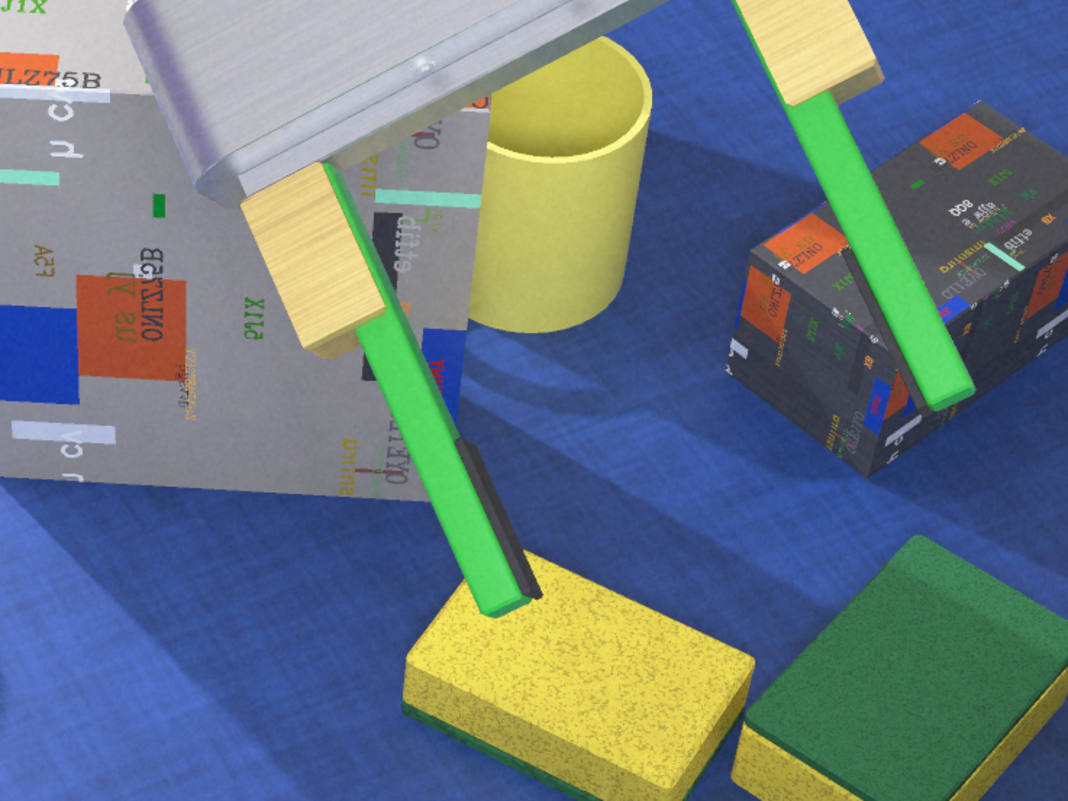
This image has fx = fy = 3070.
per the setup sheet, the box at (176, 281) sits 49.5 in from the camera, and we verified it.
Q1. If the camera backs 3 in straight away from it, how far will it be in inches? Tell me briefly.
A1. That would be 52.5 in.

